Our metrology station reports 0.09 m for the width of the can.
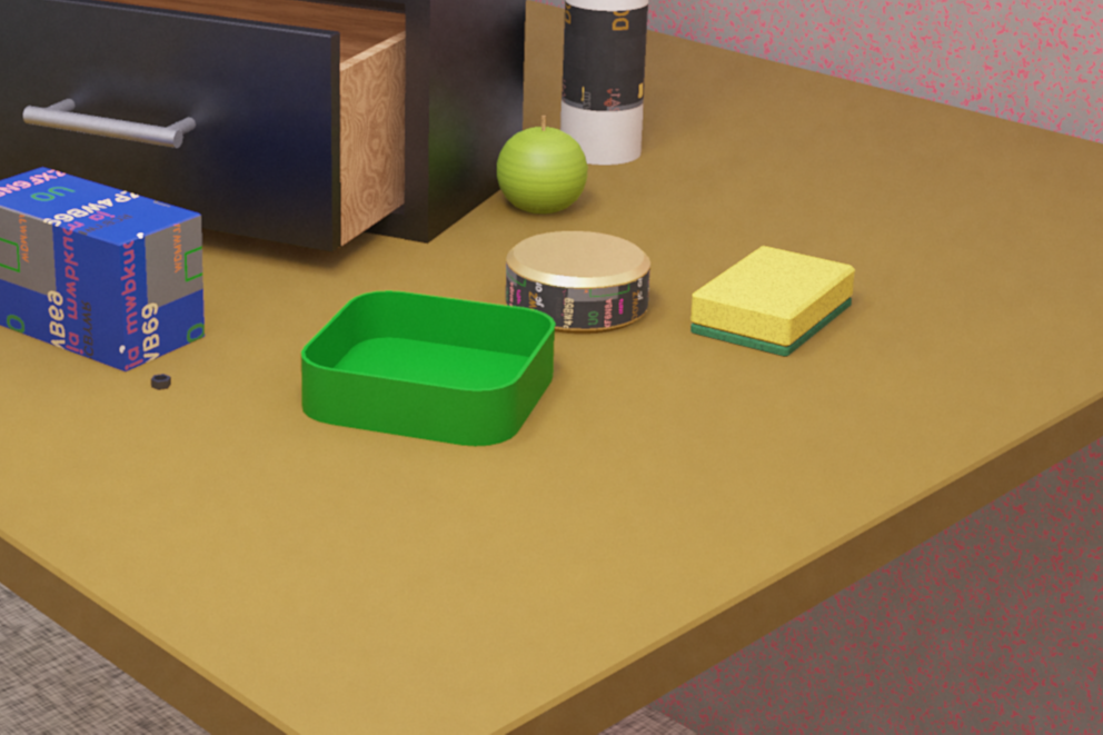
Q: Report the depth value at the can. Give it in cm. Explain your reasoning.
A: True span ≈ 9.0 cm (from the question)
Edge pixels: (506, 282), (648, 282)
Apparent span = 648 − 506 = 142 px
Focal length ≈ 1950 px
Depth = focal length × true span / apparent span = 1950 × 9.0 / 142 = 123.6 cm
